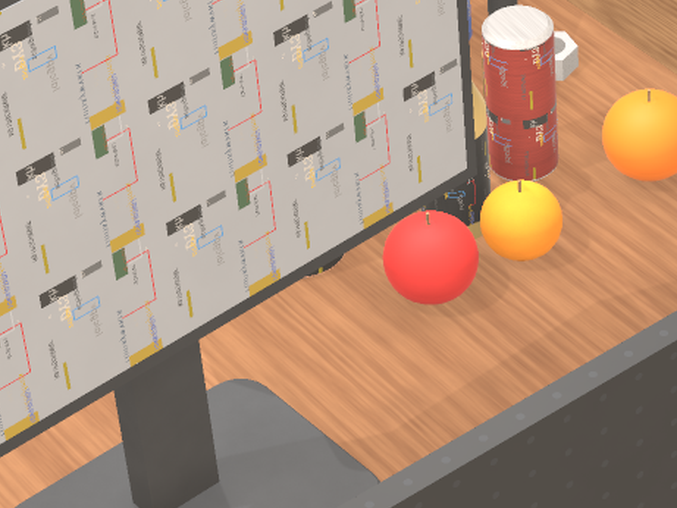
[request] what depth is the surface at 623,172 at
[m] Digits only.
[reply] 2.15
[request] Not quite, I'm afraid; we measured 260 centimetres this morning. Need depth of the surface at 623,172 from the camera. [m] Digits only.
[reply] 2.6
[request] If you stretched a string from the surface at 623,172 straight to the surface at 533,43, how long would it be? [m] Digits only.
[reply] 0.16
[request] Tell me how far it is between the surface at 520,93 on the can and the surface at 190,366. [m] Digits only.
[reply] 0.47
